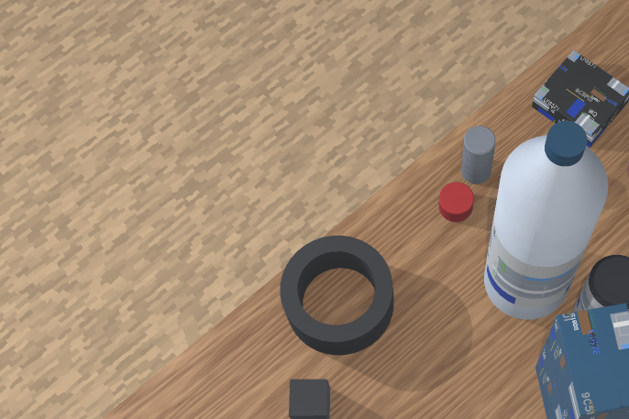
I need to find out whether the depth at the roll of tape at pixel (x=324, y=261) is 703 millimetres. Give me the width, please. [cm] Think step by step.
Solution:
Distance from the camera ≈ 100.9 cm
Opposite edges: (281, 295), (392, 295)
Span in pixels = 392 - 281 = 111 px
Focal length ≈ 1040 px
Physical span = distance from the camera * span in pixels / focal length = 100.9 * 111 / 1040 = 10.8 cm
